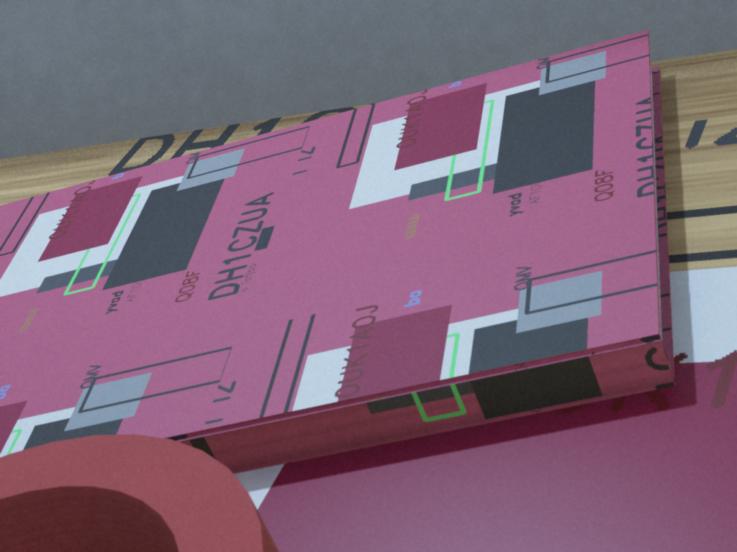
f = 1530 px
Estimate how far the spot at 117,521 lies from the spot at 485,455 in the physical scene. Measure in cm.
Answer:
8 centimeters.
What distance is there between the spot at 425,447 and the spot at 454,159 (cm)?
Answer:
10 centimeters.
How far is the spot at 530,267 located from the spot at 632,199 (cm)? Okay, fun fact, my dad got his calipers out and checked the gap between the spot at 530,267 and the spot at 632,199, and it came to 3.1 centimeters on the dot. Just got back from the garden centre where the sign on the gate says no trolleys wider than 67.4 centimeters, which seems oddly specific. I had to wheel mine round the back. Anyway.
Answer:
3.1 centimeters.
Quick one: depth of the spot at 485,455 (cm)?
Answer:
32.2 centimeters.
